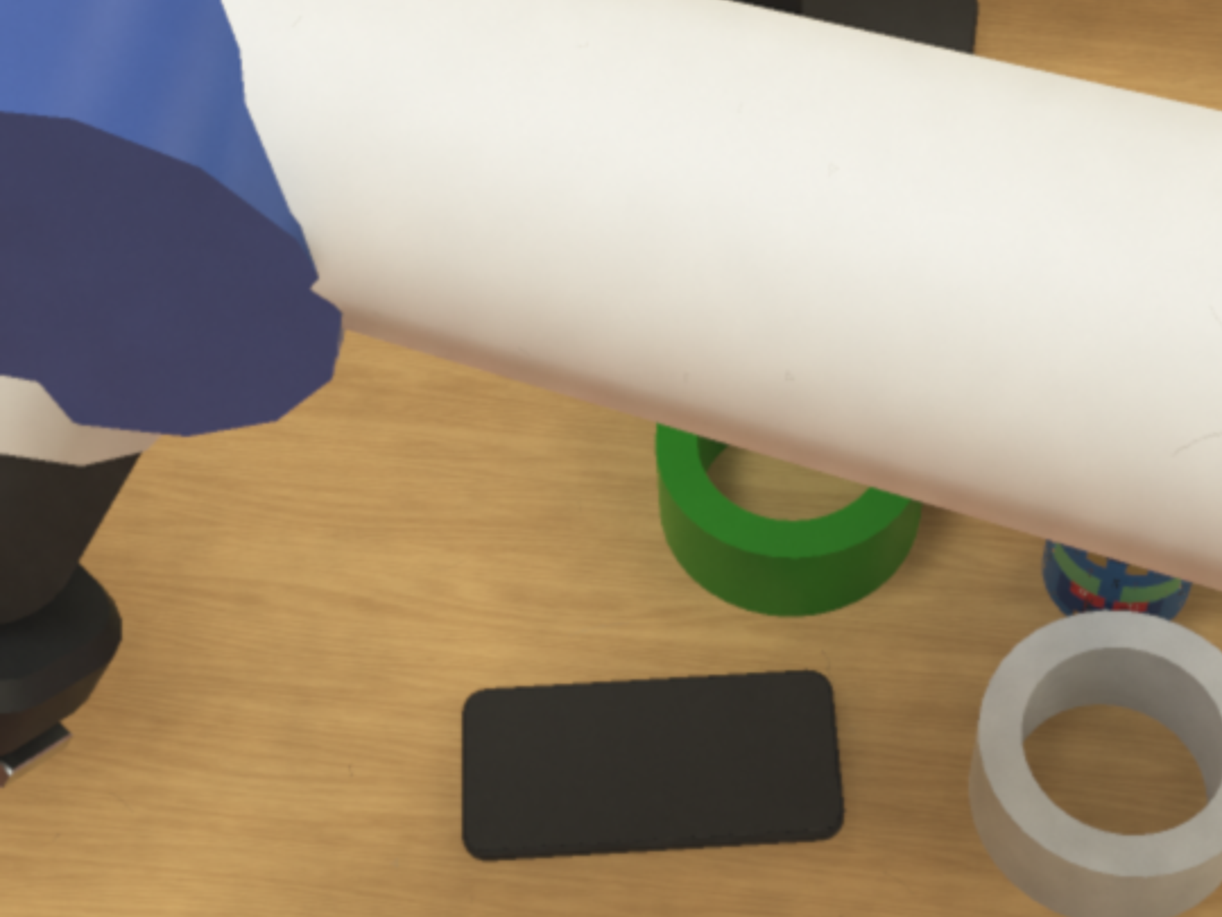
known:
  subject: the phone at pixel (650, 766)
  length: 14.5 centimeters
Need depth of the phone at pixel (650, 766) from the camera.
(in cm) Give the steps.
Physical size = 14.5 cm, as given
Edge pixels: (463, 776), (838, 754)
Size in pixels = sqrt((838 - 463)^2 + (776 - 754)^2) = 376 px
Focal length: about 2270 px
Distance = focal length * physical size / size in pixels = 2270 * 14.5 / 376 = 87.5 cm
